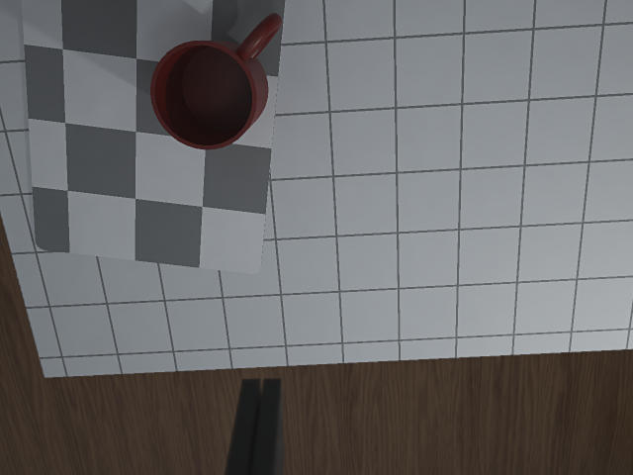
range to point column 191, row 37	42.8 cm
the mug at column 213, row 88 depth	43.7 cm
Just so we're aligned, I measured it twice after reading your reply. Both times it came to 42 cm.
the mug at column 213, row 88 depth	42 cm
